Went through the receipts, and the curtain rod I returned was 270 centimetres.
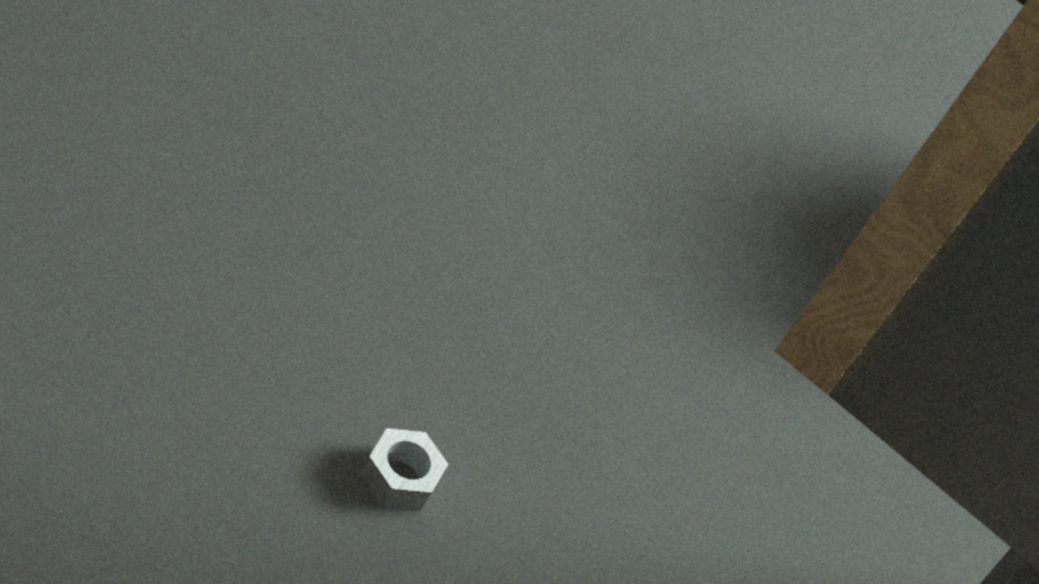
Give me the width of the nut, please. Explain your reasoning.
Depth ≈ 73.0 cm
Endpoints: (373, 452), (433, 487)
Apparent span = √((433 − 373)² + (487 − 452)²) = 69 px
Focal length ≈ 2710 px
Actual span = depth × apparent span / focal length = 73.0 × 69 / 2710 = 1.9 cm
